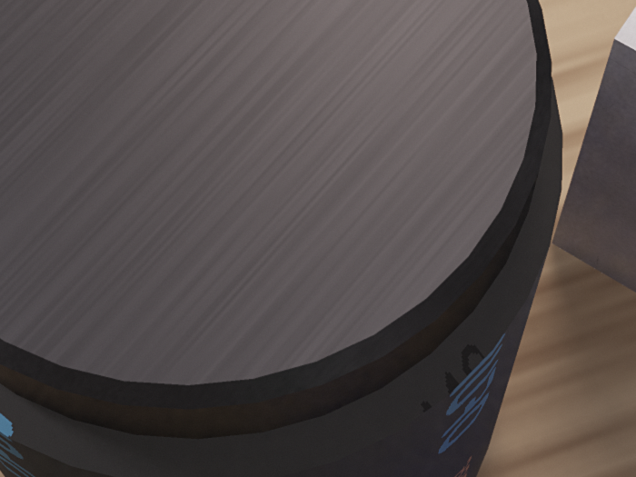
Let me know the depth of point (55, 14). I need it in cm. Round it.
Around 18 cm.
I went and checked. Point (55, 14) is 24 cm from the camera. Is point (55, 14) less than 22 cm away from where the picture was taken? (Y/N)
N.
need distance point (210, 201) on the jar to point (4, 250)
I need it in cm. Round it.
Around 3 cm.
